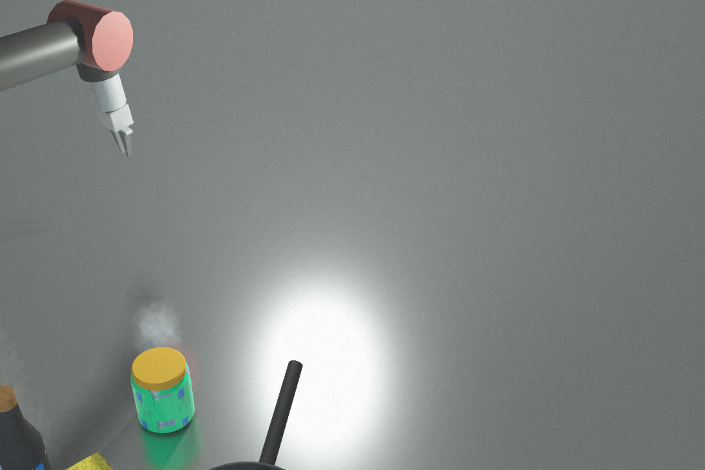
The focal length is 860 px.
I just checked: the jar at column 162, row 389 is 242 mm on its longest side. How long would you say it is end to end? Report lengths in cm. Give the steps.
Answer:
True size ≈ 24.2 cm (given)
Answer: 24.2 cm
